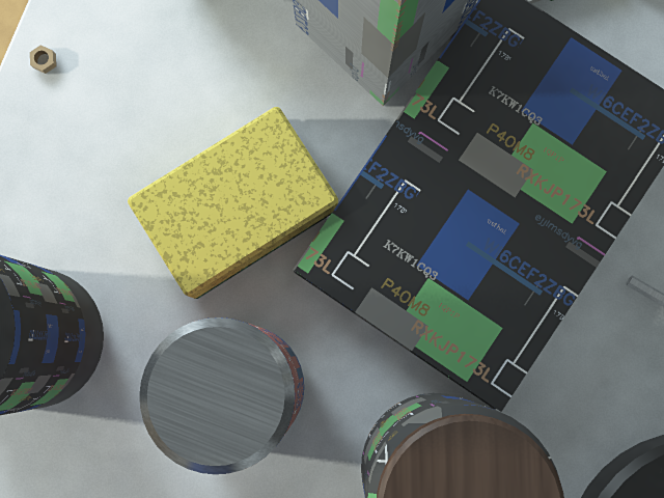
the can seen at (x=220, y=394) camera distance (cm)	42.2
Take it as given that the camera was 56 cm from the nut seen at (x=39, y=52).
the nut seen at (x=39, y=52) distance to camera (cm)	56
